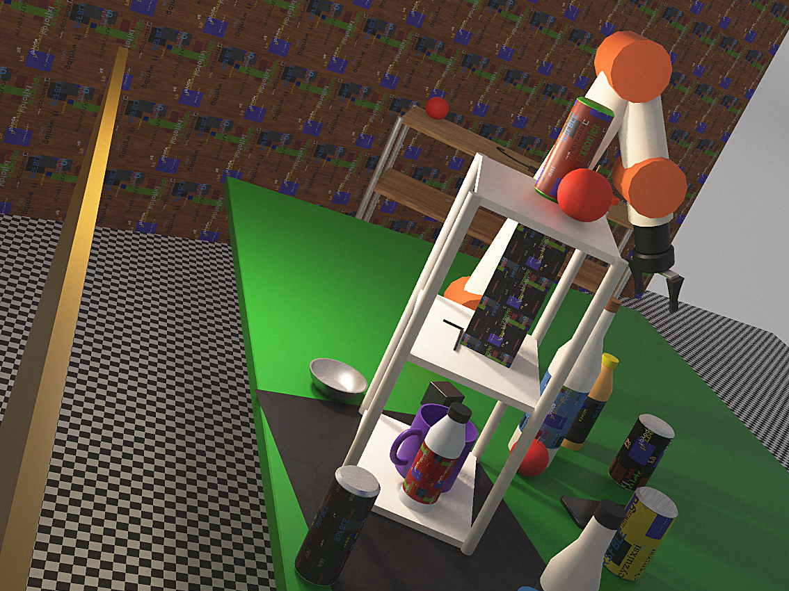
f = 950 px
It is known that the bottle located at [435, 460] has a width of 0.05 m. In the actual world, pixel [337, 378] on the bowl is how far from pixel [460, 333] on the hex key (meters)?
0.31 m
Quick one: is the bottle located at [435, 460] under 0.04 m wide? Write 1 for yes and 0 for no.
0
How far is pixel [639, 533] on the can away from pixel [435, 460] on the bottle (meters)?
0.32 m
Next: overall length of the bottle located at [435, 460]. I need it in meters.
0.16 m end to end.
